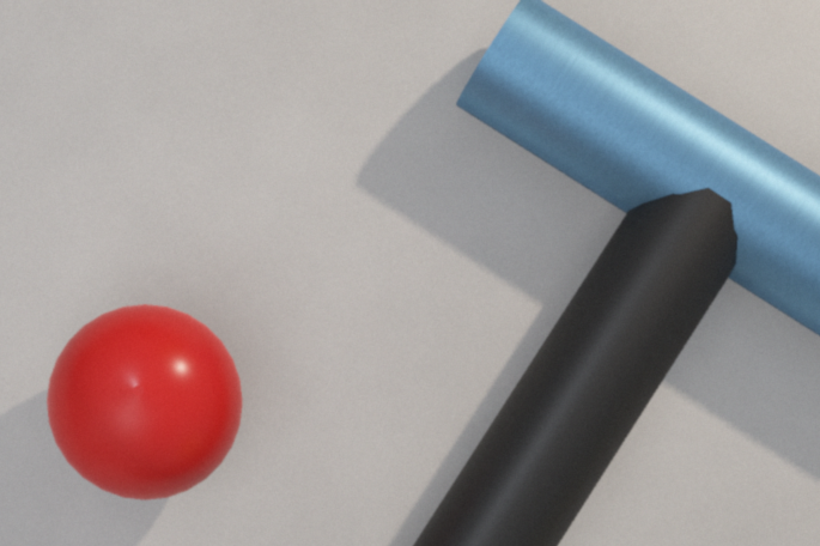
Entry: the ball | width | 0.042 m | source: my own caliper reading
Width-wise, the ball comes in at 0.042 m.
